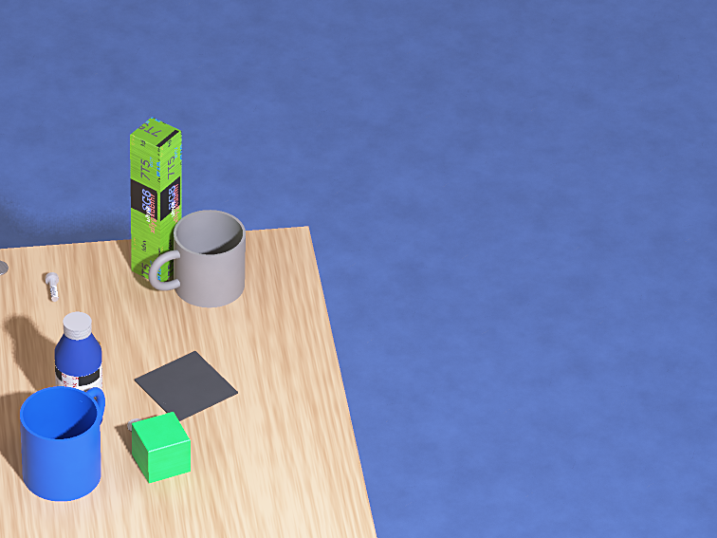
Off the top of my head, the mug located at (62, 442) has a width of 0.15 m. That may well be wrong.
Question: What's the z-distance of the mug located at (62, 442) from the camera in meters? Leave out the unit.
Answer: 3.46

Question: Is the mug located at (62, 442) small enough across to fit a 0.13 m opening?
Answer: Yes.

